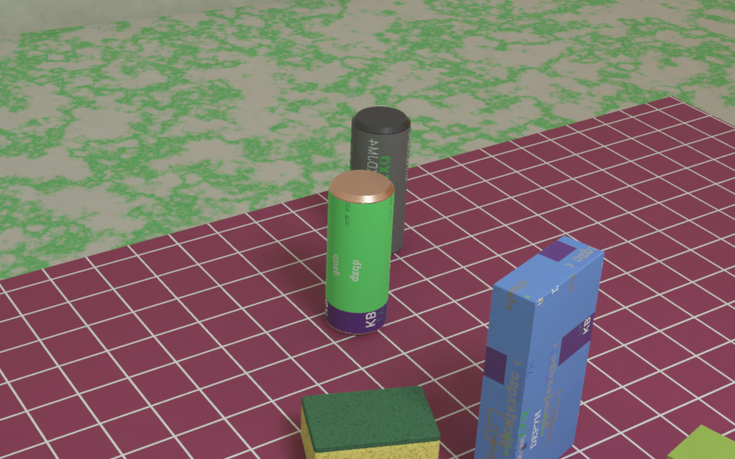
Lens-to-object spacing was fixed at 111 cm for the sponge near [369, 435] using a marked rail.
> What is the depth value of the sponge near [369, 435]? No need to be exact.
111 cm.
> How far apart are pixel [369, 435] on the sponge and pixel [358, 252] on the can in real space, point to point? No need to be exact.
23 cm.
